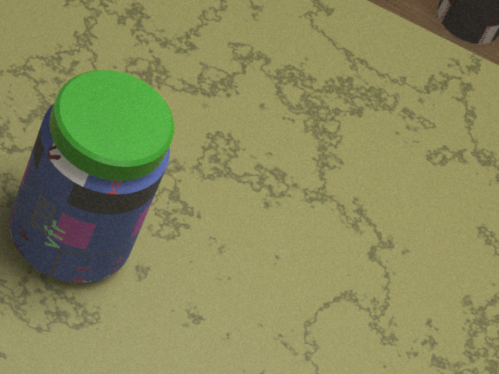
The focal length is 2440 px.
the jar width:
6.2 centimetres
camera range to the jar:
114.3 centimetres
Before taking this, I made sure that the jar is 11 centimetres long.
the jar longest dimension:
11 centimetres
